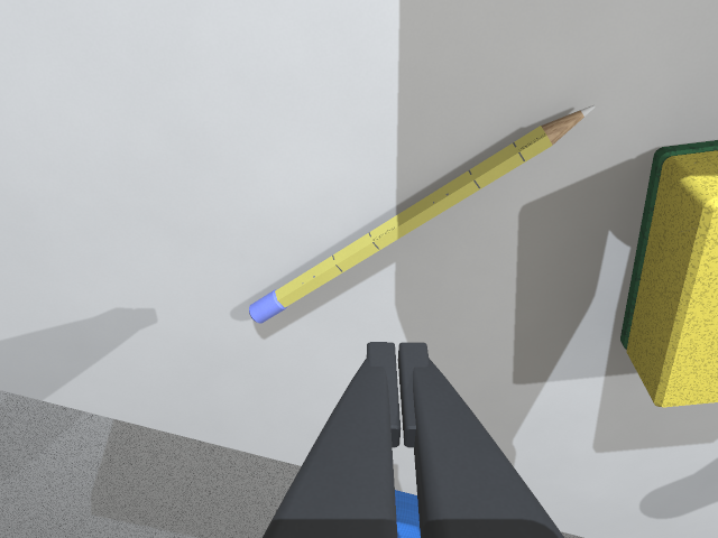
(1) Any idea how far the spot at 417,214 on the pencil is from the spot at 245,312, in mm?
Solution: 82 millimeters
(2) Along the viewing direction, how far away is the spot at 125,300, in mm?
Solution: 229 millimeters
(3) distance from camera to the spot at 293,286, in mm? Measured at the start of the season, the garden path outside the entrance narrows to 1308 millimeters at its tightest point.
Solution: 218 millimeters
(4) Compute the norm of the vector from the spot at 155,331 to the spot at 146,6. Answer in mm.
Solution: 126 millimeters
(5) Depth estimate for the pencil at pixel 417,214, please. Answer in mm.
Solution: 198 millimeters
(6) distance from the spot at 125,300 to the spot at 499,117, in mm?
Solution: 155 millimeters
